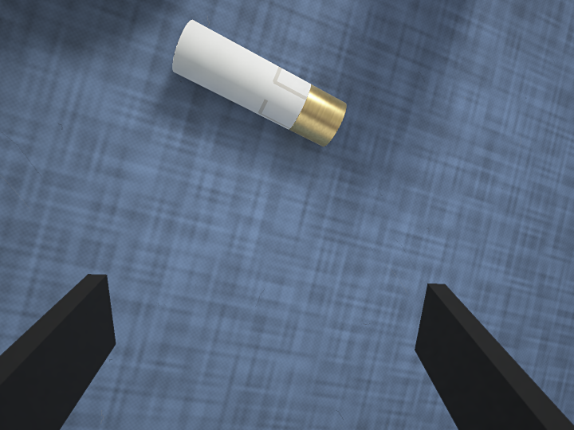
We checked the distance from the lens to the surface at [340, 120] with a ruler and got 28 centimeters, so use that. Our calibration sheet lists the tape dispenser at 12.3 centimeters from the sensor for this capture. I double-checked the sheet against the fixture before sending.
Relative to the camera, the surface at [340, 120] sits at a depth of 28 centimeters.
